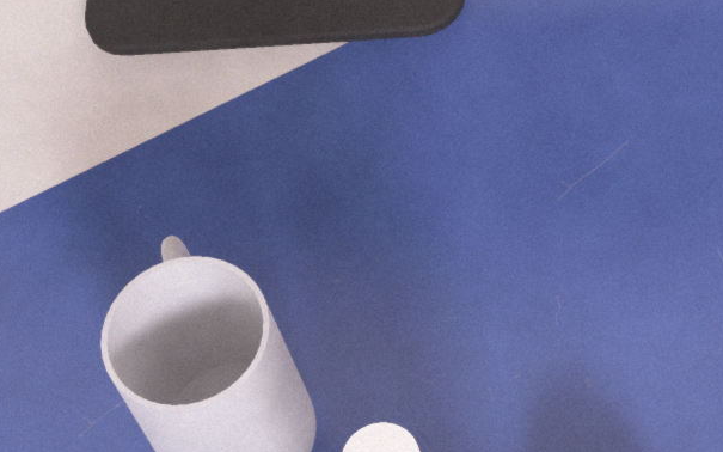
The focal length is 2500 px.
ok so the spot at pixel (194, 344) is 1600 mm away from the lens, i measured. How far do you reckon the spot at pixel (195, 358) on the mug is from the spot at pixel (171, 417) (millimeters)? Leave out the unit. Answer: 141
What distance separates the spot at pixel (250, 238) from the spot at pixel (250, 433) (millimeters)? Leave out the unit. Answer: 207
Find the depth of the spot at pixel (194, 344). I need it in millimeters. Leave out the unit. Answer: 1600
